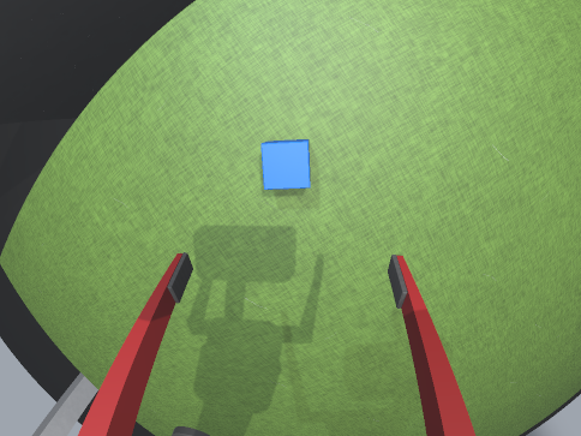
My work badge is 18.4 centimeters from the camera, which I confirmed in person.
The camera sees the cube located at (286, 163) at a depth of 19.6 centimeters.
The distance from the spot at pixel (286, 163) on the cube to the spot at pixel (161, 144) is 12.6 centimeters.
